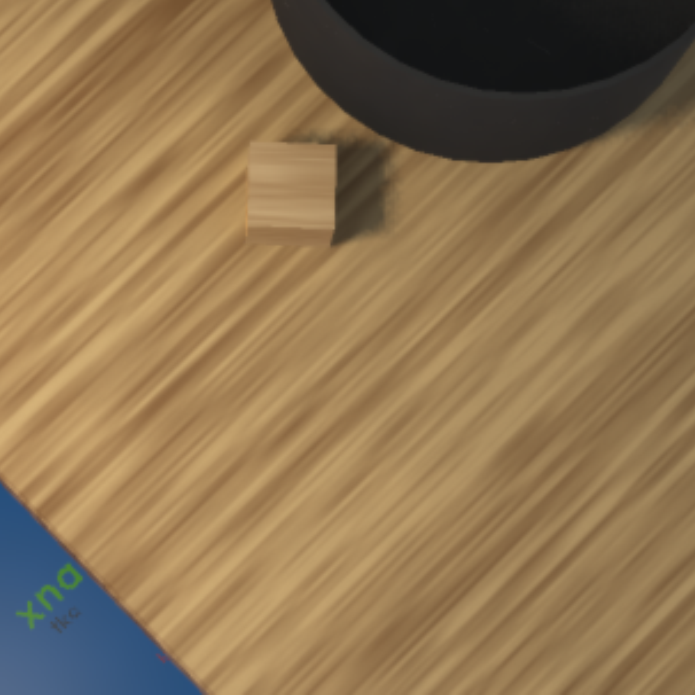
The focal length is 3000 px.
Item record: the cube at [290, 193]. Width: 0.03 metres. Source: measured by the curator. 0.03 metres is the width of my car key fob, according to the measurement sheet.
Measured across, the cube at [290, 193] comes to 0.03 metres.
